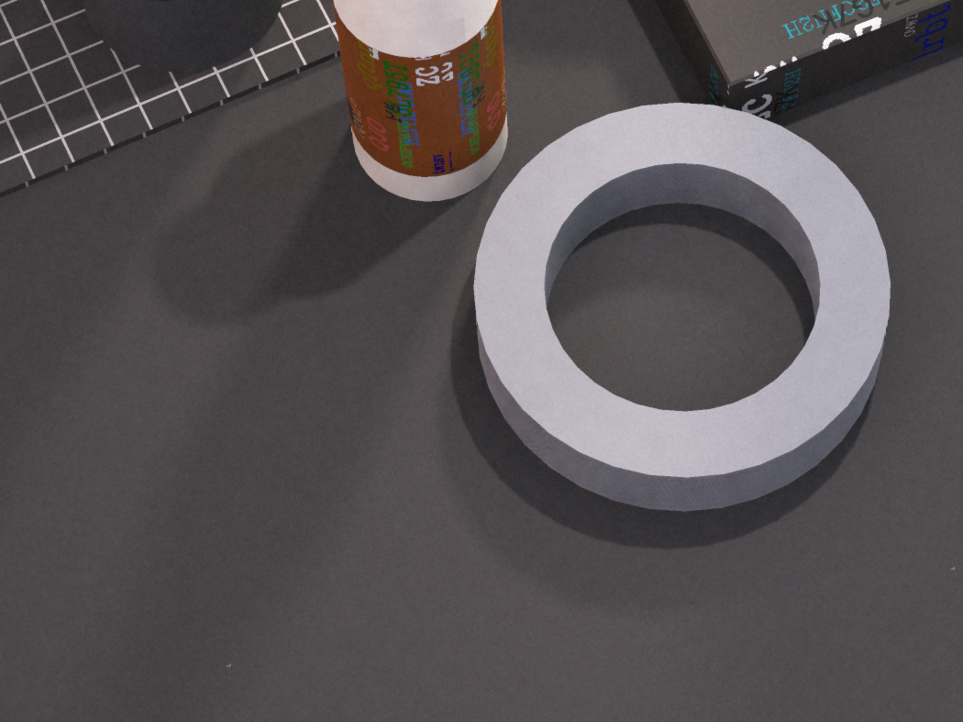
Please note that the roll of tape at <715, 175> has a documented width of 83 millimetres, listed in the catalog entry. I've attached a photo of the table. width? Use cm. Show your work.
Physical span = 8.3 cm (given)
There's nothing to calculate: the width is 8.3 cm.
